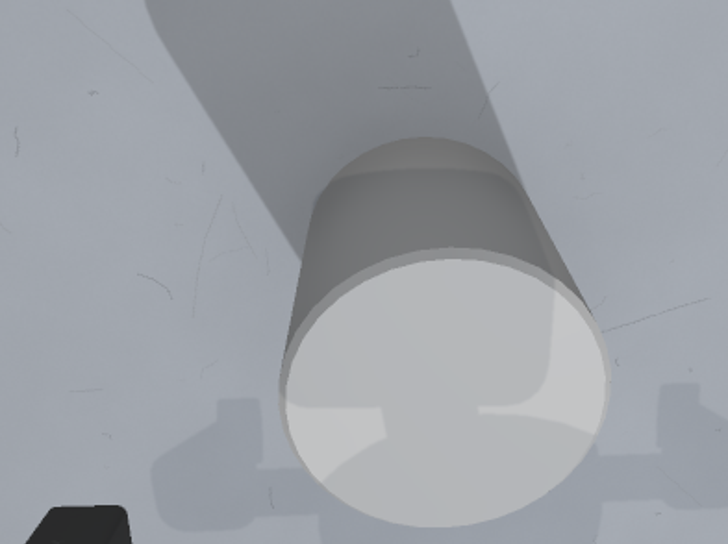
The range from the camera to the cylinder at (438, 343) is 0.119 meters.
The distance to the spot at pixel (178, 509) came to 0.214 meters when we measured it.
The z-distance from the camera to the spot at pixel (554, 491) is 0.212 meters.
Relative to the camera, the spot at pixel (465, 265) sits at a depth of 0.113 meters.
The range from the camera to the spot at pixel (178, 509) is 0.214 meters.
